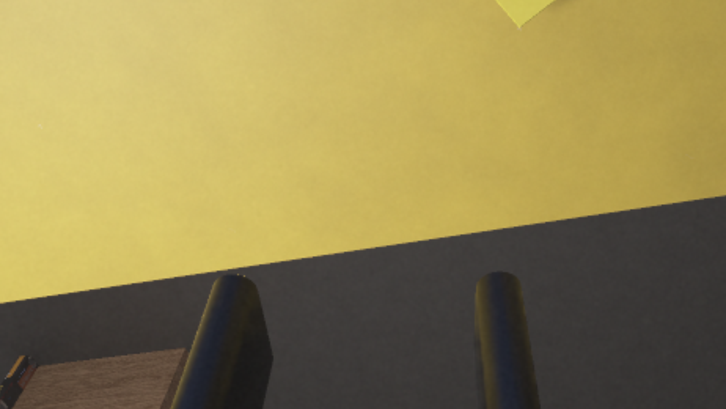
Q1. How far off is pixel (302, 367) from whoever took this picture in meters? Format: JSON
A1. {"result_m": 2.064}

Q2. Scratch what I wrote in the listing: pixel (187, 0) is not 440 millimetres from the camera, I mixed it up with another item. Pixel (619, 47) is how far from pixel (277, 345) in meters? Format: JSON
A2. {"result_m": 1.736}

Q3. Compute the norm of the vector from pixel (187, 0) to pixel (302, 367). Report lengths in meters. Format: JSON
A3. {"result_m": 1.754}

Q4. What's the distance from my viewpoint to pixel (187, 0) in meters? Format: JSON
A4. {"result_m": 0.421}

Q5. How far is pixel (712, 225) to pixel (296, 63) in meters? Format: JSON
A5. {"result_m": 1.436}

